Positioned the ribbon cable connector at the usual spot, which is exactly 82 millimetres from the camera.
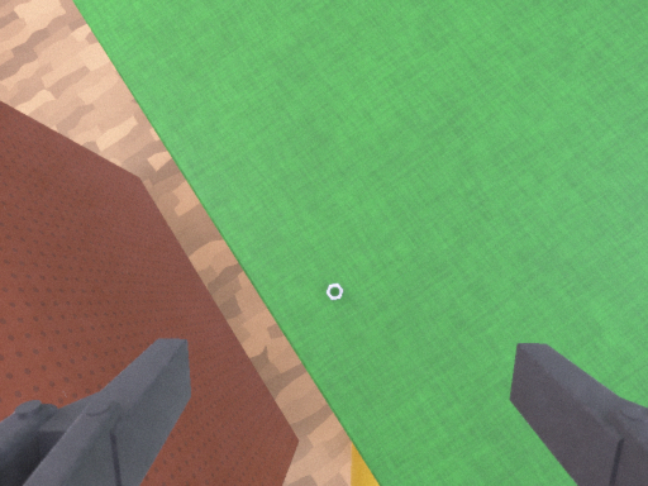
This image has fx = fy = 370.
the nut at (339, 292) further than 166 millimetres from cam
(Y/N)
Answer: Y
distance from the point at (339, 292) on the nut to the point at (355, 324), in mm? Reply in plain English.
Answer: Straight-line distance, the point at (339, 292) on the nut to the point at (355, 324): 23 millimetres.
